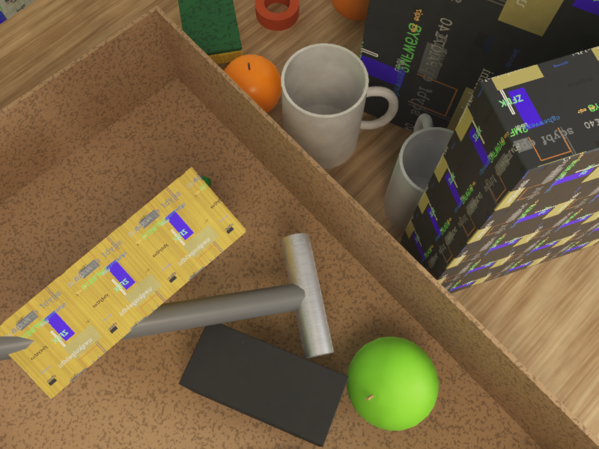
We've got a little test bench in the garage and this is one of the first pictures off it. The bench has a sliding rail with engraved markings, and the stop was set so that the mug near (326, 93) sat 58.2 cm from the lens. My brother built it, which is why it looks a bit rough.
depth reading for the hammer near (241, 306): 44.1 cm
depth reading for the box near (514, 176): 28.9 cm
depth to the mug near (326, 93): 58.2 cm
